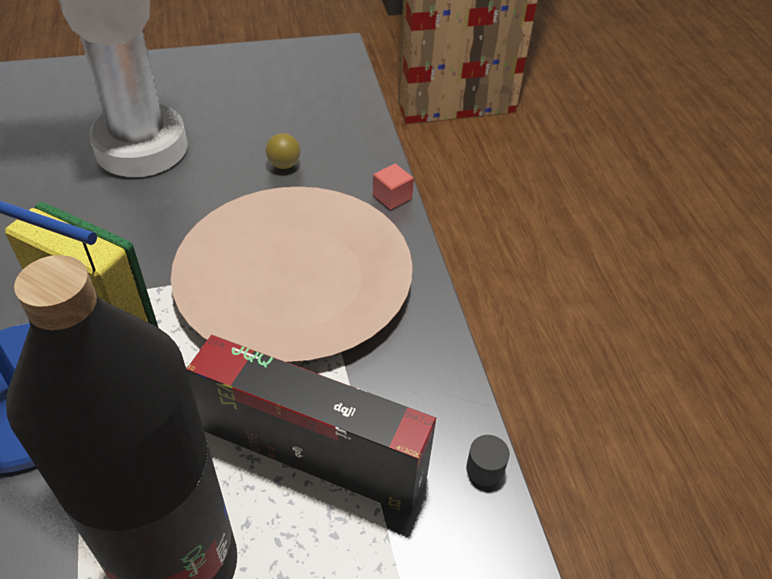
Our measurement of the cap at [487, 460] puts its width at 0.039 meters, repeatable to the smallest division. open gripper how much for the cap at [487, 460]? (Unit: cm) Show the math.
Actual span = 3.9 cm, as given
No estimate is needed, so the answer is 3.9 cm.
